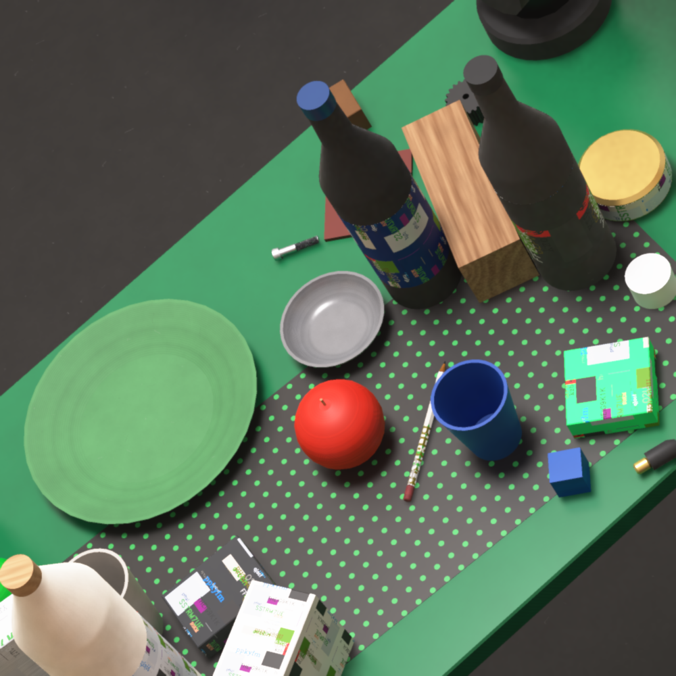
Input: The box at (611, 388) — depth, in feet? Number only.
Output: 7.2
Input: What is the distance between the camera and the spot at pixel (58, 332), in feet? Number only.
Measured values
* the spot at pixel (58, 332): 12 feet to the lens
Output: 12
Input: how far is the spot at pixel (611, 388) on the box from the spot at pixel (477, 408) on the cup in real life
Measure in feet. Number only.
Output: 0.4
